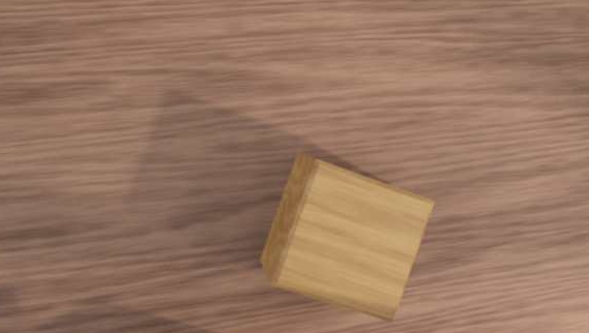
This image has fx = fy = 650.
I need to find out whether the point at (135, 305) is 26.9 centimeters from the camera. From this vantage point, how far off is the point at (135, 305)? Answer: approximately 19.5 centimeters
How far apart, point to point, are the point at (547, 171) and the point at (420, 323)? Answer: approximately 6.6 centimeters
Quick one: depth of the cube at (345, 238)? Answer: approximately 16.7 centimeters
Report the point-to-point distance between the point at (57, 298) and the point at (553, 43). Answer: approximately 17.2 centimeters
